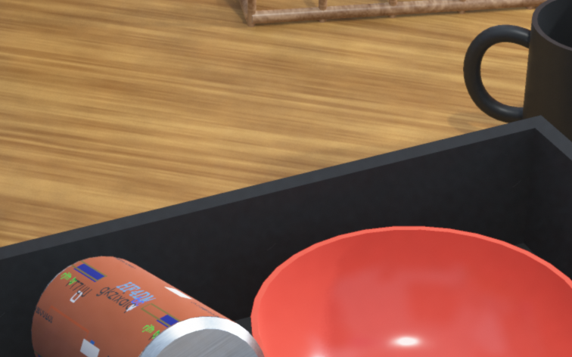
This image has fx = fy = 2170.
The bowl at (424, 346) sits 107.2 cm from the camera.
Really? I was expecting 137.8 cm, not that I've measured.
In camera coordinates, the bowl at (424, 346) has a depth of 107.2 cm.
